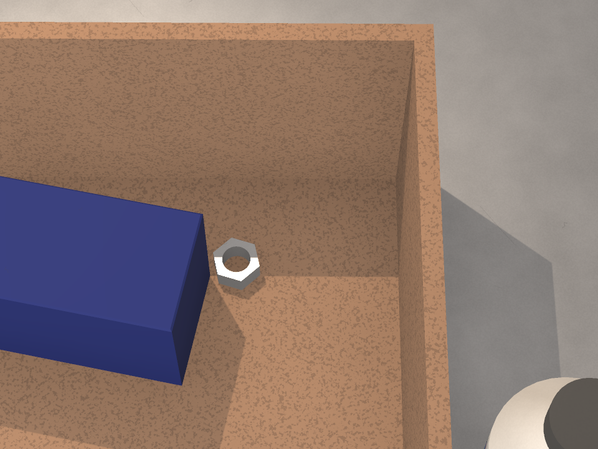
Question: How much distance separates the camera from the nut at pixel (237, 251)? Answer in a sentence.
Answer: The nut at pixel (237, 251) is at a depth of 67.4 cm.

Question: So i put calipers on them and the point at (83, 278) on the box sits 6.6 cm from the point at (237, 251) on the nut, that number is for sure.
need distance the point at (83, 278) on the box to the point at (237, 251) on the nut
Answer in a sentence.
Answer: In the real scene, the point at (83, 278) on the box and the point at (237, 251) on the nut are separated by 6.6 cm, point to point.

